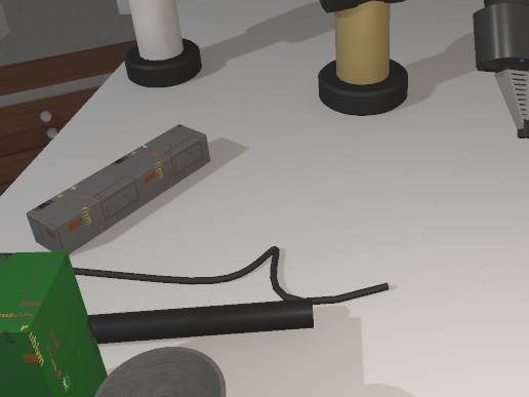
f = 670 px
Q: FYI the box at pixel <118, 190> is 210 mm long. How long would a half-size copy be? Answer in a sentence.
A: Going by the figure you gave, it's 105 mm.
